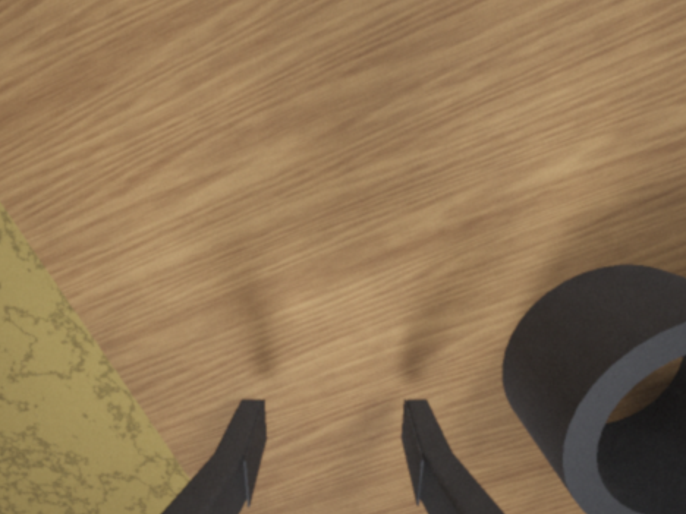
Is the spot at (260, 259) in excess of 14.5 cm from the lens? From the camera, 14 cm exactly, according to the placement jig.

no

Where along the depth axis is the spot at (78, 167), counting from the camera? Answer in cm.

Seen from the camera, the spot at (78, 167) lies at a depth of 13 cm.

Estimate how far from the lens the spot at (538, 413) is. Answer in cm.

The range from the camera to the spot at (538, 413) is 12.4 cm.

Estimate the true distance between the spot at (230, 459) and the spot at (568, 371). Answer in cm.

Going straight from the spot at (230, 459) to the spot at (568, 371) covers 11.7 cm.

